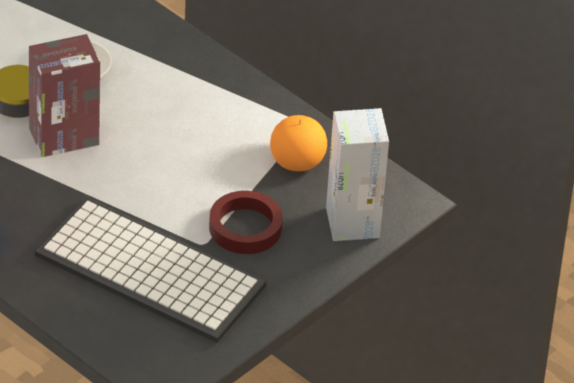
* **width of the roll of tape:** 0.1 m
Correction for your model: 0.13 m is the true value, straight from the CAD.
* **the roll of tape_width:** 0.13 m
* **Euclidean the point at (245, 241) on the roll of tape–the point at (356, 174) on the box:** 0.24 m
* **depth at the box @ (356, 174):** 6.12 m
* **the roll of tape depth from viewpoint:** 6.18 m
